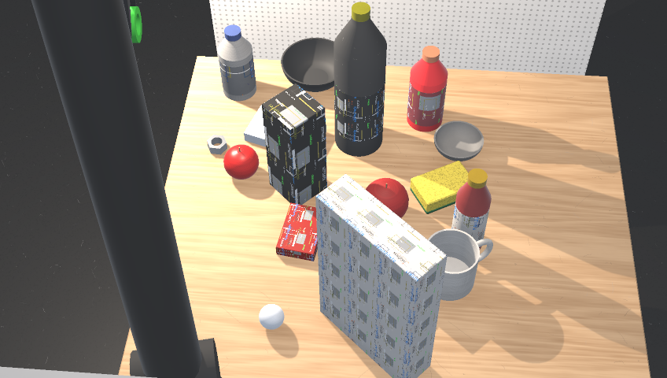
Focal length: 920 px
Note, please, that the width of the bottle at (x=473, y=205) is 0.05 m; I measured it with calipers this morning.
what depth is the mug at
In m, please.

1.42 m

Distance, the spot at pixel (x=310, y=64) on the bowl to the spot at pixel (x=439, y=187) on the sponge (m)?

0.37 m

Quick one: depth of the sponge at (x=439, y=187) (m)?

1.48 m

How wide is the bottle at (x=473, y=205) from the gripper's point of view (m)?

0.05 m

